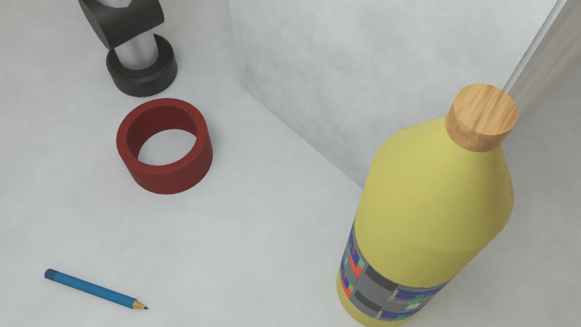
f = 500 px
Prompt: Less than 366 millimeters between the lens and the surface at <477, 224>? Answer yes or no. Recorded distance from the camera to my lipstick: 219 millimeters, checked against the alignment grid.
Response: yes

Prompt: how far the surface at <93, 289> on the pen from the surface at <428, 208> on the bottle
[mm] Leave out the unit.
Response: 364

